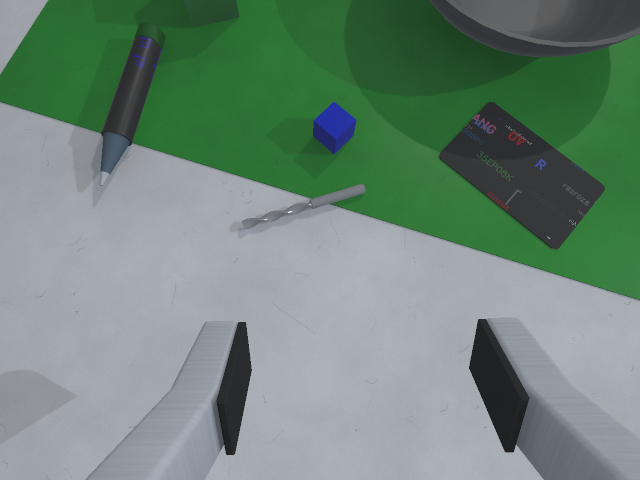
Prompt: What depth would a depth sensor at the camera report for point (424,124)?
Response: 0.261m

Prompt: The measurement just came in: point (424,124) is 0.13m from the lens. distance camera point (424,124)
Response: 0.13m

